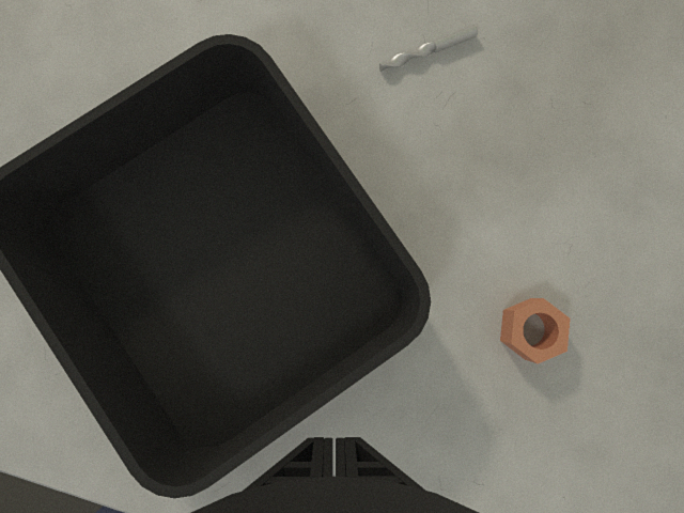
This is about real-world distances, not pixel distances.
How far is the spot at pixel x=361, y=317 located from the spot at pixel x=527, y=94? 17.5 cm.
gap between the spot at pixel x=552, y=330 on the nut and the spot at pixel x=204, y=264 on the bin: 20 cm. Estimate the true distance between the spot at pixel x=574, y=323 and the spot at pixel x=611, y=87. 14.6 cm.
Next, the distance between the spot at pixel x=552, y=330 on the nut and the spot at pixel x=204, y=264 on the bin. 20 cm.
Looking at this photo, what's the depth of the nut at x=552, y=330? 25.3 cm.
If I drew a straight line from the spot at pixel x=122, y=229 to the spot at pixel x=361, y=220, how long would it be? 13.8 cm.
